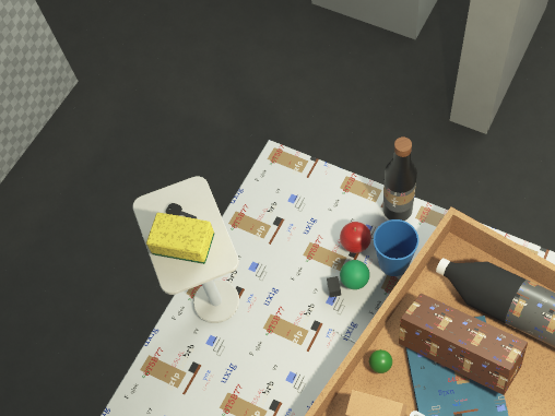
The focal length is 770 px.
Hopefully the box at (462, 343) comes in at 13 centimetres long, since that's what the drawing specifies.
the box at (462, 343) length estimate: 21.3 centimetres
